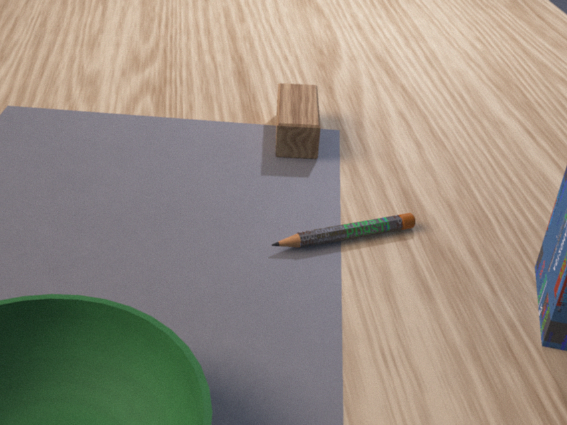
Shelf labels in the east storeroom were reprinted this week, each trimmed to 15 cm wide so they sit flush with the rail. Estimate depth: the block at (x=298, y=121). Approx. 49.4 cm
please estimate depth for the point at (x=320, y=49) Approx. 67.4 cm
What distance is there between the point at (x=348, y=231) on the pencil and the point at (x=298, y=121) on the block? Approx. 10.3 cm
